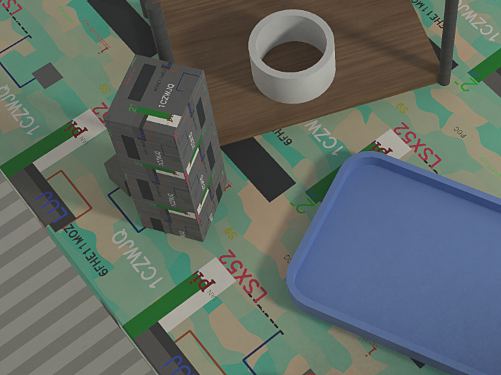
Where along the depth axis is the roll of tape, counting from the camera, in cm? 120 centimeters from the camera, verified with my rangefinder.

120 centimeters.

